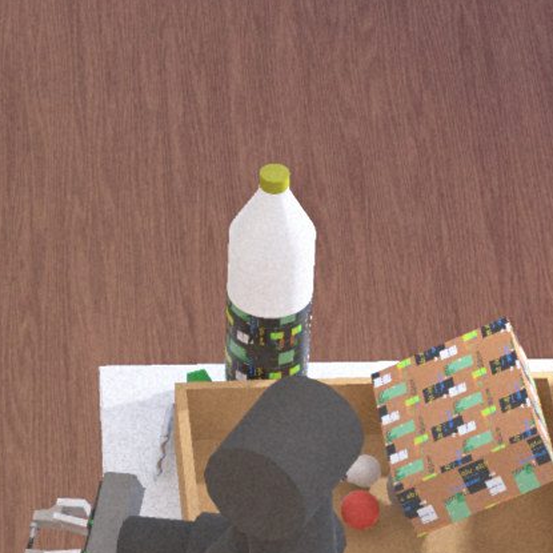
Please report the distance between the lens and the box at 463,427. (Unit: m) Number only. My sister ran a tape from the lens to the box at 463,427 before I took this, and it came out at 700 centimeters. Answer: 7
